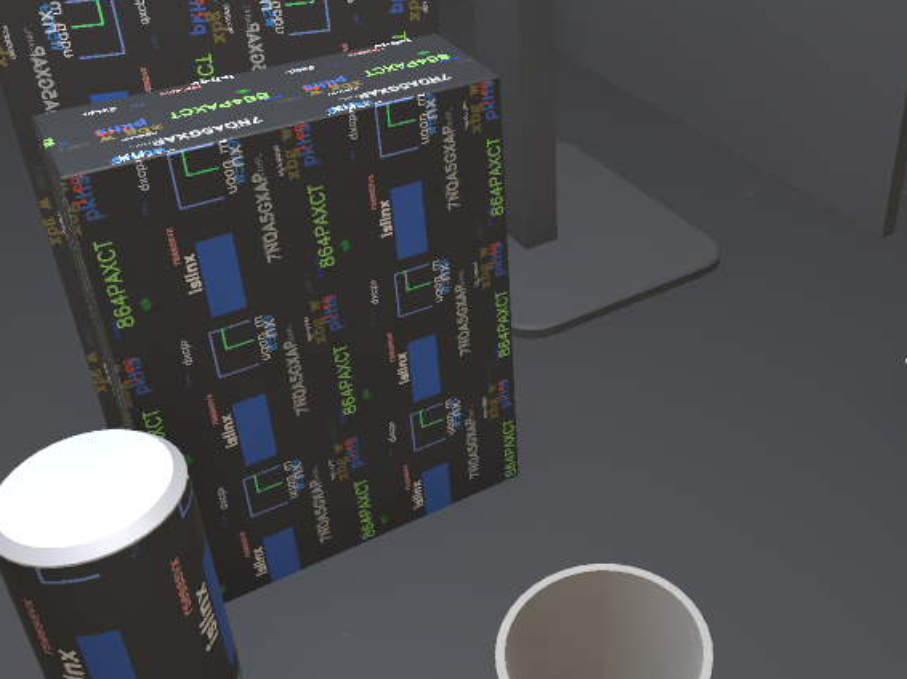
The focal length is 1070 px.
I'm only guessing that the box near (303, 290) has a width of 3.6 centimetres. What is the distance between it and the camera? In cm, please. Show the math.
True span ≈ 16.8 cm
Edge pixels: (105, 366), (506, 246)
Apparent span = sqrt((506 - 105)^2 + (366 - 246)^2) = 419 px
Distance from the camera = focal length * true span / apparent span = 1070 * 16.8 / 419 = 42.9 cm
